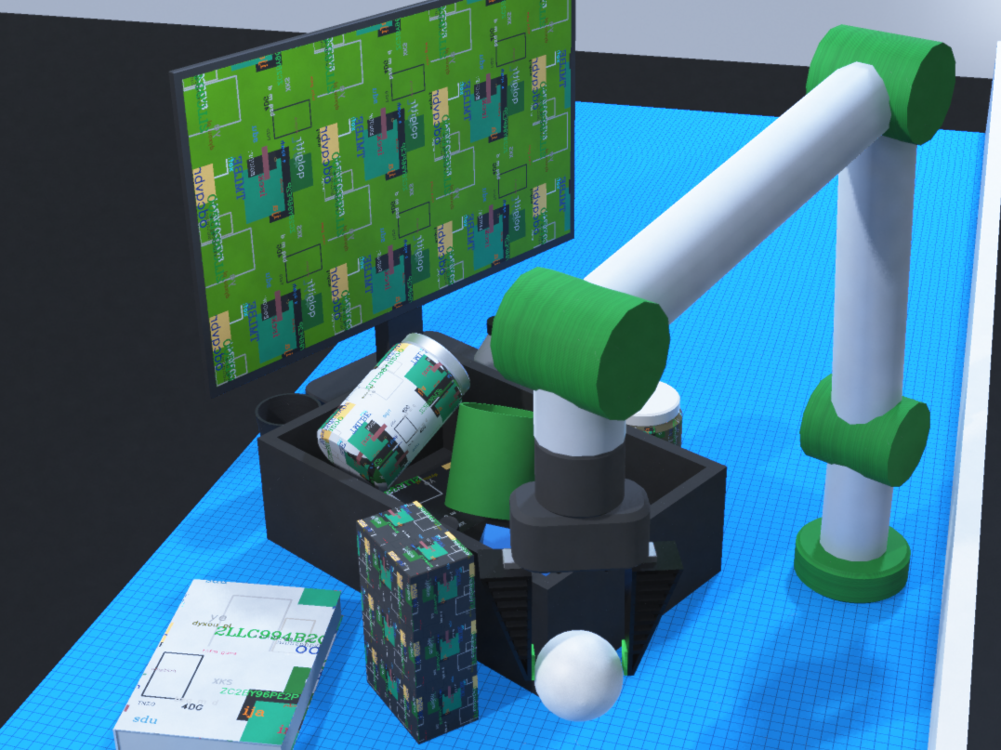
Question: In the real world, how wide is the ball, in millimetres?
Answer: Close to 64 mm.

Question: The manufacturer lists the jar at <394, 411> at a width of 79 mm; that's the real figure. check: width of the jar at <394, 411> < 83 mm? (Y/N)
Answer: Y

